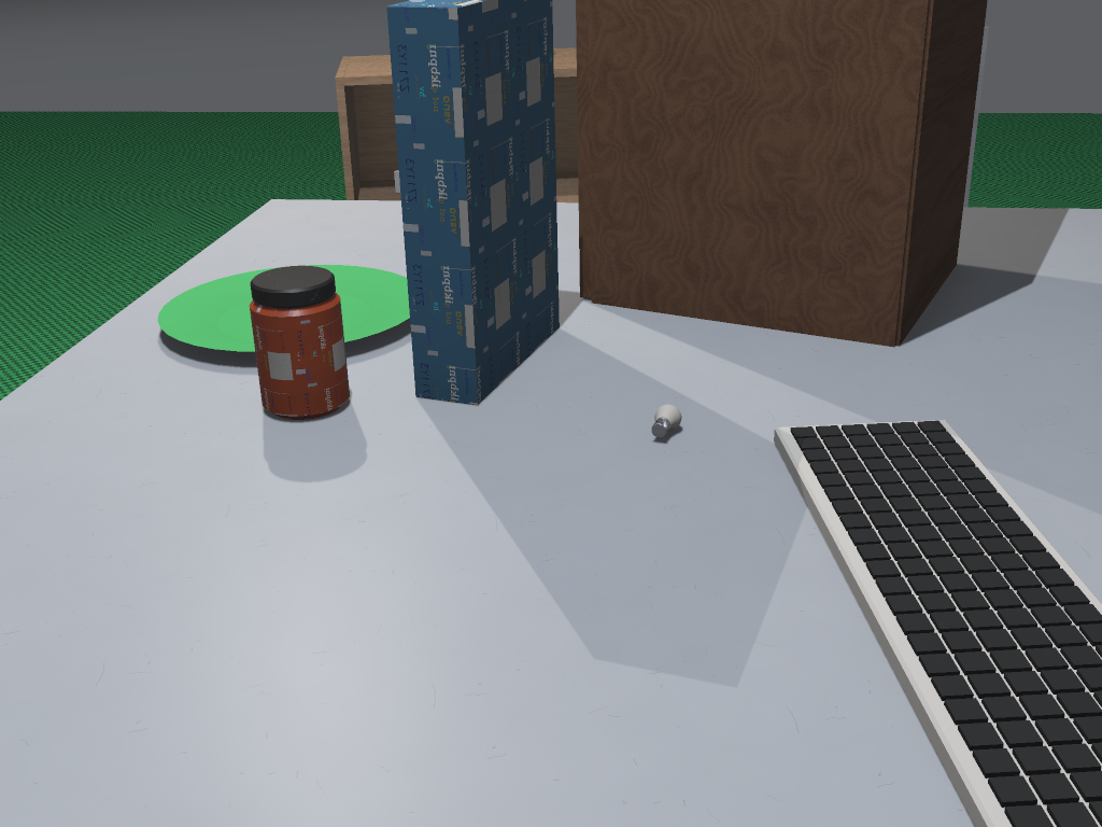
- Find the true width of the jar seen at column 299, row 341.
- 68 mm.
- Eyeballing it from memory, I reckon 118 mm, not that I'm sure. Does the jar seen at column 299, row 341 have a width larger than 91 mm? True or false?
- False.
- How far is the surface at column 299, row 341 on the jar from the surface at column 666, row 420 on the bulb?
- 288 mm.
